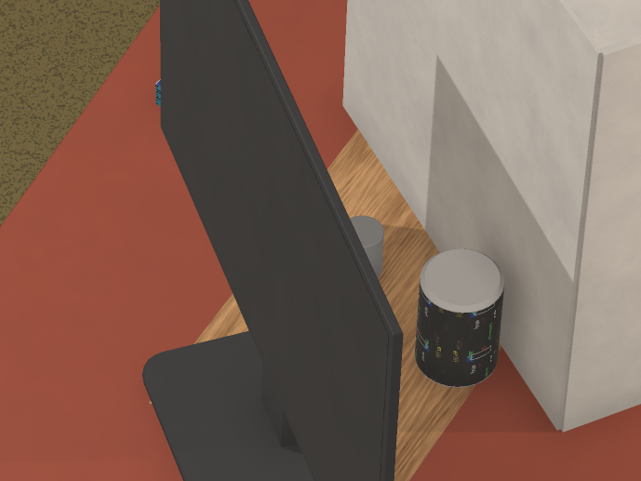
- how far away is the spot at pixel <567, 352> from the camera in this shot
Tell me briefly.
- Somewhere near 11.6 feet.
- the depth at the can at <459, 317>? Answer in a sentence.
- It's about 11.7 feet away.
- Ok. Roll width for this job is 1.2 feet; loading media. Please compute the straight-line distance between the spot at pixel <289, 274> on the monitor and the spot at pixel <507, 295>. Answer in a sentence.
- I get 1.1 feet.
